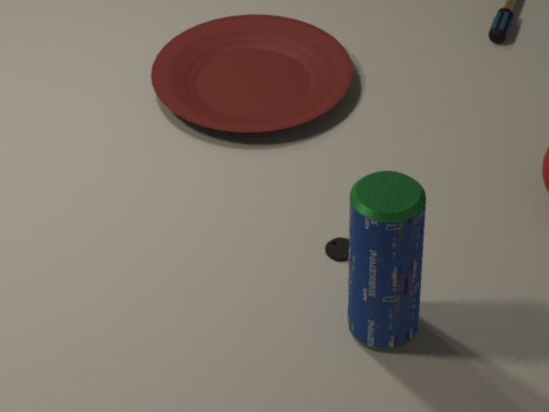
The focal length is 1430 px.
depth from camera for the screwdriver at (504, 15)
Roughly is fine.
54 inches.
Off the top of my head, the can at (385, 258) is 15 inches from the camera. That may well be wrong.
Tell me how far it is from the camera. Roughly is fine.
39 inches.
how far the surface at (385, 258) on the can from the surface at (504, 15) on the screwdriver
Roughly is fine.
18 inches.
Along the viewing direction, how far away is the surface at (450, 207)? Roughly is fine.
46 inches.
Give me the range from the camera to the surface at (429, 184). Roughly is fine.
47 inches.
